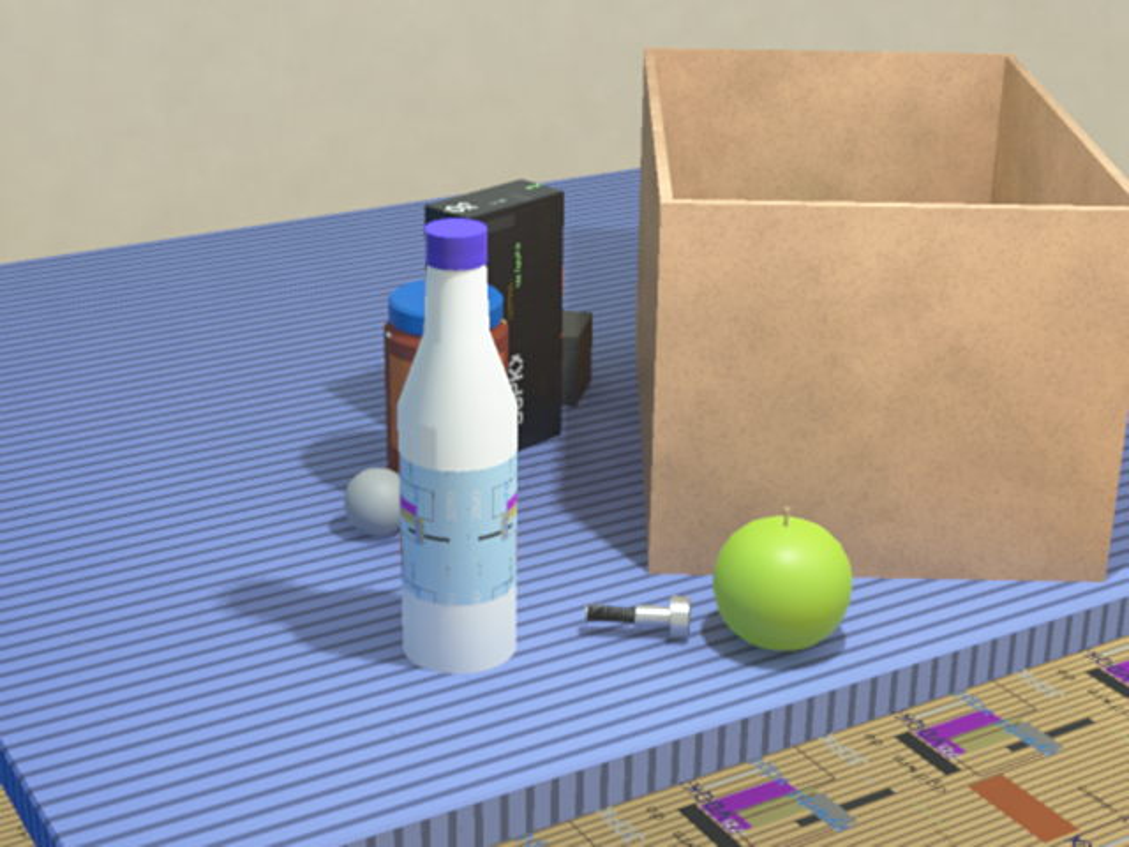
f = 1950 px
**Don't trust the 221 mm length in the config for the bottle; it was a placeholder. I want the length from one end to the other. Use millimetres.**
236 mm end to end.

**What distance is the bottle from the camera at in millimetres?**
The camera is 962 mm from the bottle.

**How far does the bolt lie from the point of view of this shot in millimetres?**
About 1038 mm.

